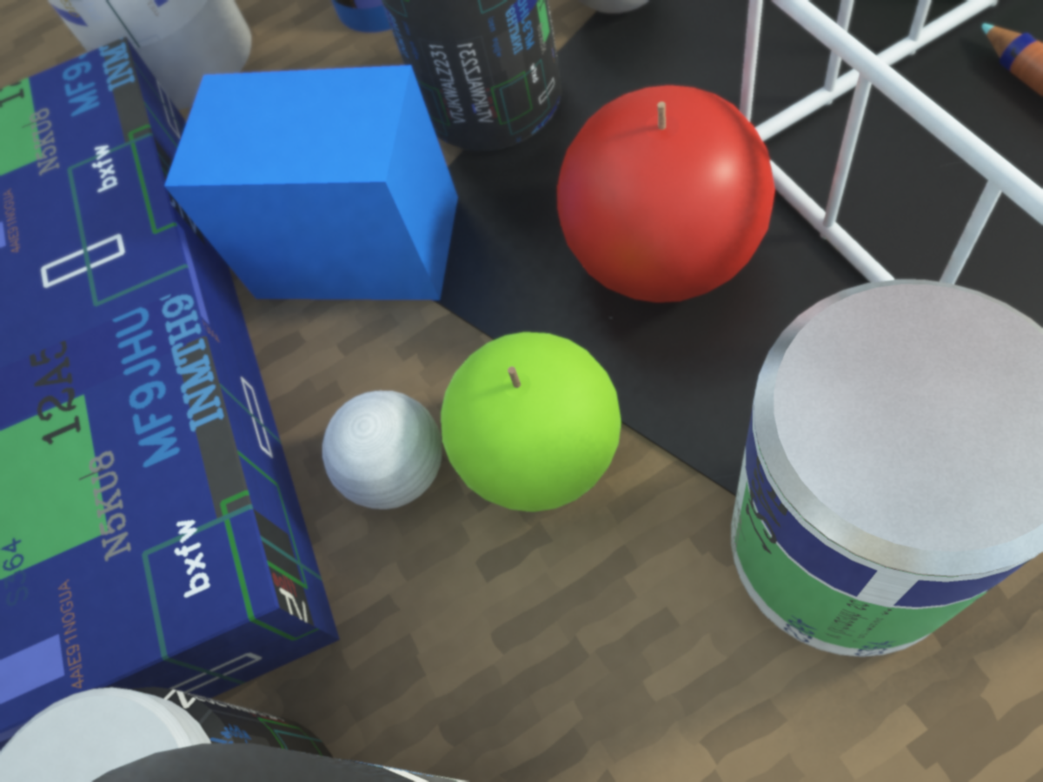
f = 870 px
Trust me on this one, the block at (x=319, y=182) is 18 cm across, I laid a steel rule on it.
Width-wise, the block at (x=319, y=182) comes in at 18 cm.
